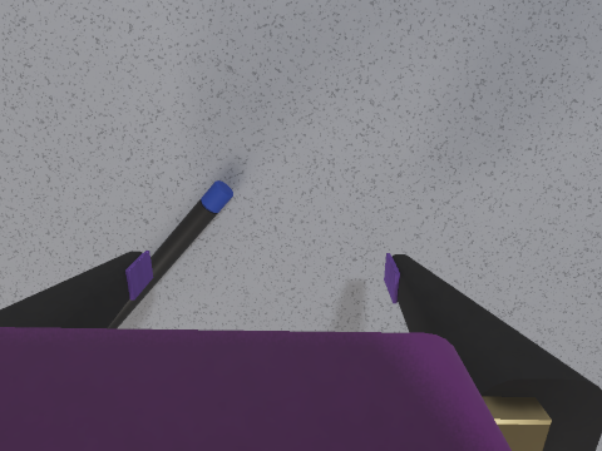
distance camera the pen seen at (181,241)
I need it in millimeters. 168 mm.
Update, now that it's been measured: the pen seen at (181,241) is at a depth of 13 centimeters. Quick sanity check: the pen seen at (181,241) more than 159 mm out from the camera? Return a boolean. False
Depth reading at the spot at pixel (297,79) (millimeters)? 120 mm.
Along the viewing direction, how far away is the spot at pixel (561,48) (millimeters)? 115 mm.
